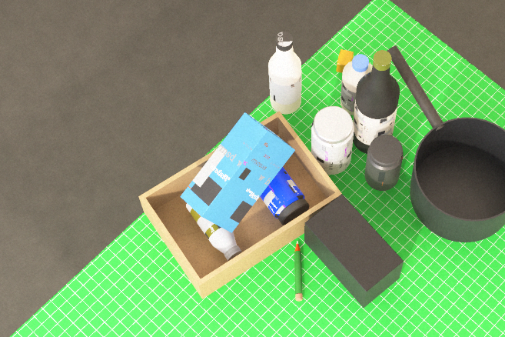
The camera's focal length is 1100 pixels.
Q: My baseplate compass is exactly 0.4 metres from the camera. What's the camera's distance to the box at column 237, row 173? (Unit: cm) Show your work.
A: Actual size: about 18.4 cm
Edges: (203, 217), (270, 130)
Size in the image = sqrt((270 - 203)^2 + (217 - 130)^2) = 110 px
Distance = focal length * actual size / size in the image = 1100 * 18.4 / 110 = 184.0 cm
